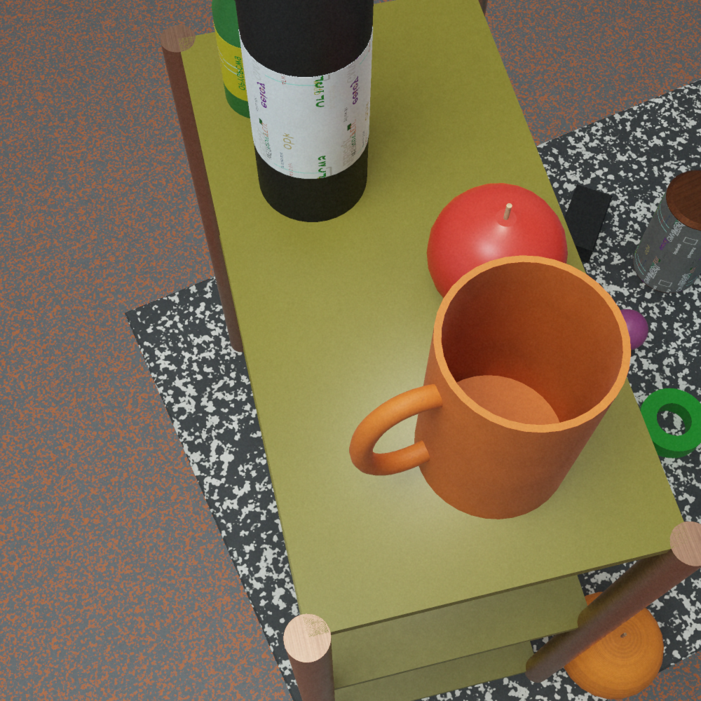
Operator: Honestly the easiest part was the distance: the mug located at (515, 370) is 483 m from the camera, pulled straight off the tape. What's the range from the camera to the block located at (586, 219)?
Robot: about 996 mm
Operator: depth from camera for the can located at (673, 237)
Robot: about 909 mm
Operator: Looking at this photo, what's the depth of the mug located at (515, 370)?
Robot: It looks closer to 483 mm, so I'd double-check that 483 m.
